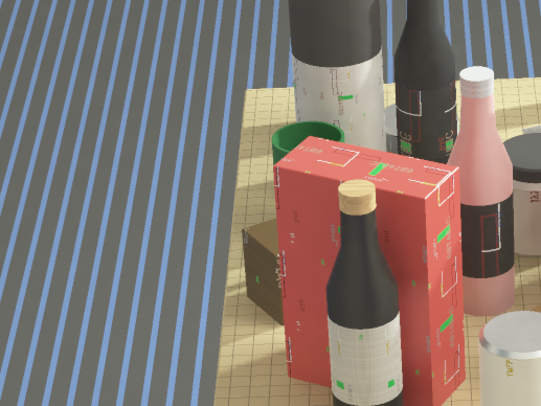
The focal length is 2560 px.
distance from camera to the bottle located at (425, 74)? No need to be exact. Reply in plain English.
Its depth is about 2.5 meters.
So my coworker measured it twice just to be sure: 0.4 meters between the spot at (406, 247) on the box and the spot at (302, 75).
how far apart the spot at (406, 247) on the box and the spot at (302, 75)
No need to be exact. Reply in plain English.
I get 0.4 meters.
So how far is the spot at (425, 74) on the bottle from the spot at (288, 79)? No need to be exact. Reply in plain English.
Straight line: 2.1 meters.
